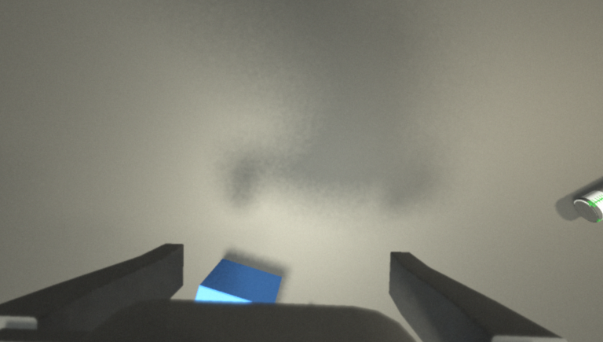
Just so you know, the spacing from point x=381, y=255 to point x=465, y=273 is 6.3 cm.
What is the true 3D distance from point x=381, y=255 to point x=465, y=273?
6.3 cm.
